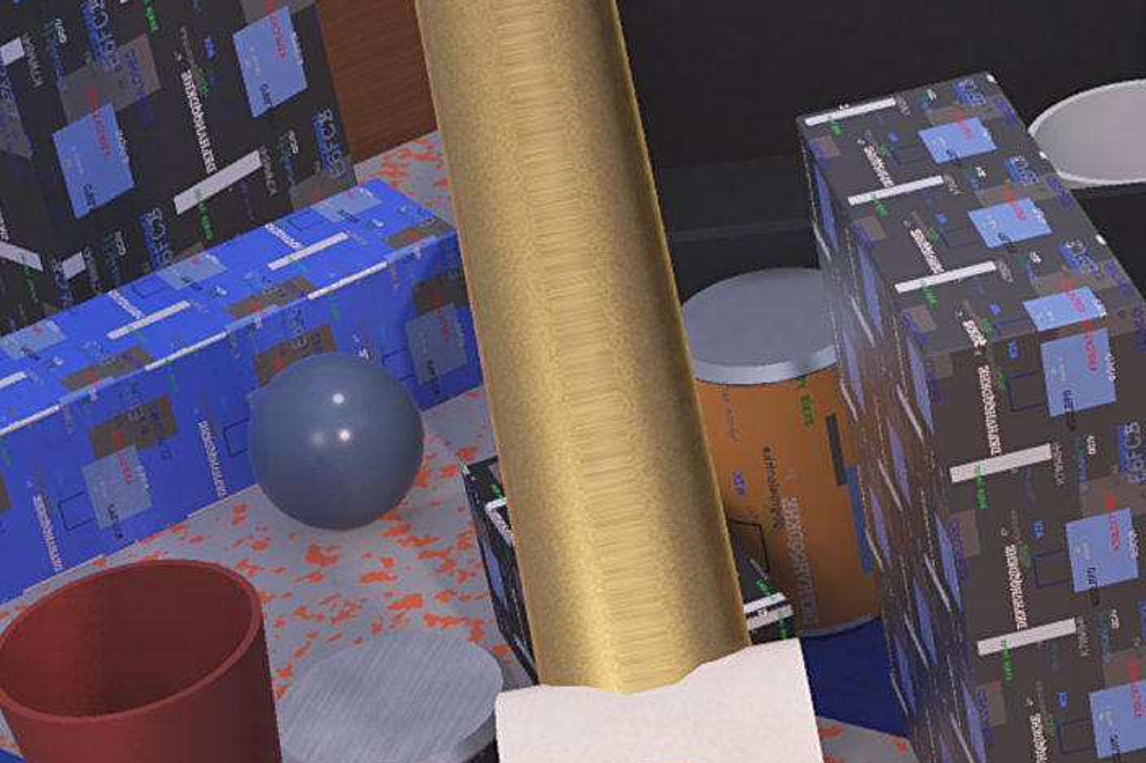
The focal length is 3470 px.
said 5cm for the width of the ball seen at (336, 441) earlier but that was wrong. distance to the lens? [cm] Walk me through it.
True span ~ 6.5 cm
Edge pixels: (248, 441), (424, 441)
Span in pixels = 424 - 248 = 176 px
Depth = focal length * true span / span in pixels = 3470 * 6.5 / 176 = 128.2 cm
